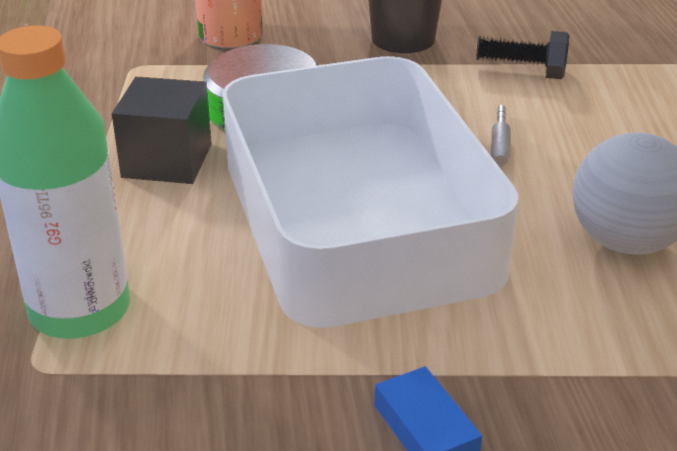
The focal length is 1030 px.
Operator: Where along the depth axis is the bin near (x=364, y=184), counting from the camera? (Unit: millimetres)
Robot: approximately 672 millimetres
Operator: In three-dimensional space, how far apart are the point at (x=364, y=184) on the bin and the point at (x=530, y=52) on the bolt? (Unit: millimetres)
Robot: approximately 199 millimetres
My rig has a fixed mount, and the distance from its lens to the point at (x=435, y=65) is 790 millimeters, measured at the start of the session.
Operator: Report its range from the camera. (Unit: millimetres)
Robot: 790 millimetres
